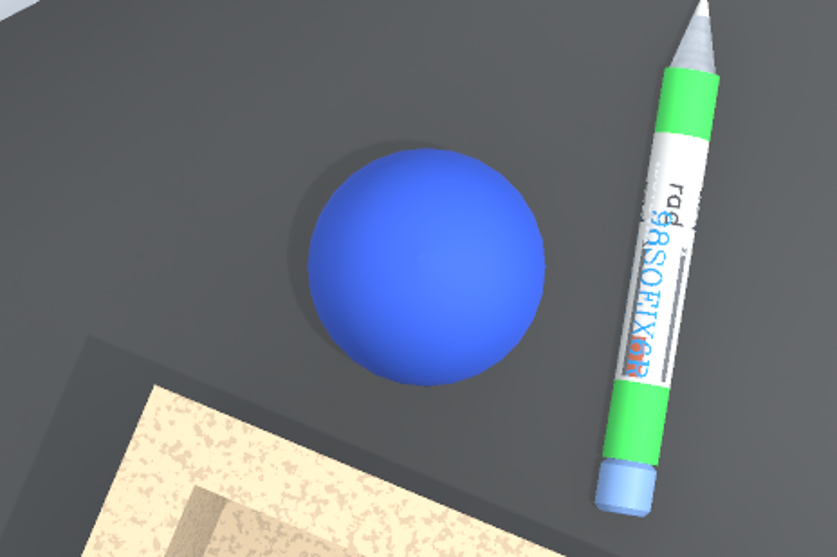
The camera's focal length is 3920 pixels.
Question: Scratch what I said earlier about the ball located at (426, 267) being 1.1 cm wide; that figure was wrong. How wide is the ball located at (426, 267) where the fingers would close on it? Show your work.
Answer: Depth ≈ 61.5 cm
Edge pixels: (343, 350), (510, 183)
Apparent span = sqrt((510 - 343)^2 + (350 - 183)^2) = 236 px
Actual span = depth * apparent span / focal length = 61.5 * 236 / 3920 = 3.7 cm
